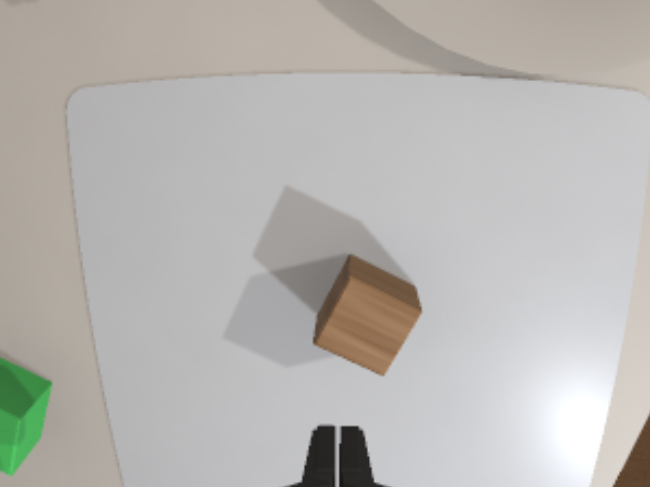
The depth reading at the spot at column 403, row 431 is 318 mm.
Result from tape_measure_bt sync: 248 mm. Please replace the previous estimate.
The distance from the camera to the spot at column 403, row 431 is 248 mm.
